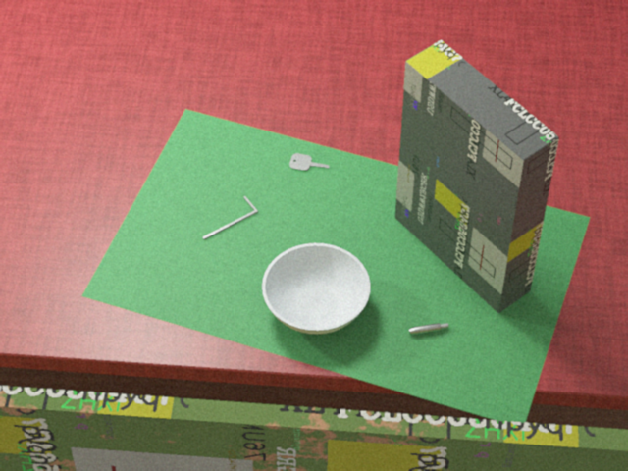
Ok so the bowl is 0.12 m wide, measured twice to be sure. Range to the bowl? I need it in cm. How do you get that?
Actual span = 12.0 cm, as given
Edges: (263, 288), (369, 288)
Span in the image = 369 - 263 = 106 px
Focal length ~ 1560 px
Distance from the camera = focal length * actual span / span in the image = 1560 * 12.0 / 106 = 176.6 cm
